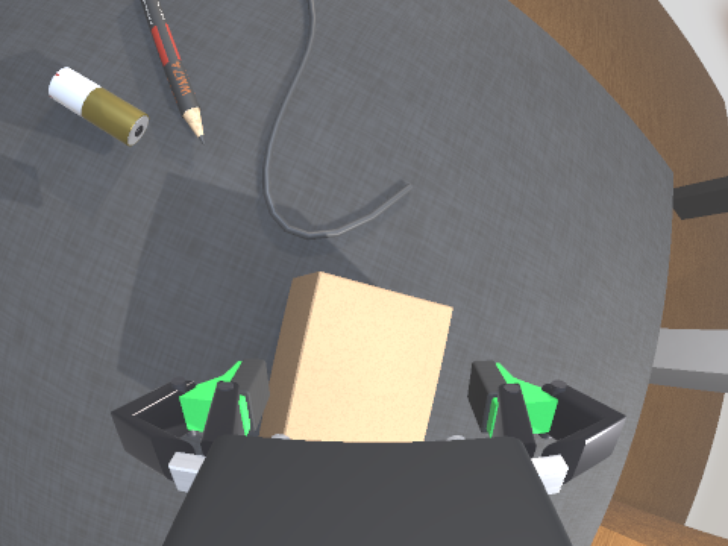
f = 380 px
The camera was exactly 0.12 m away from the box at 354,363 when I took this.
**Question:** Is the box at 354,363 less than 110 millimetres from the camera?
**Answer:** No.

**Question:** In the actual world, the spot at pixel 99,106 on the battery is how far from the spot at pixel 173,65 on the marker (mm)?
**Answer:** 38

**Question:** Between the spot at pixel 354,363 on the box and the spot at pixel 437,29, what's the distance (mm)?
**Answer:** 201

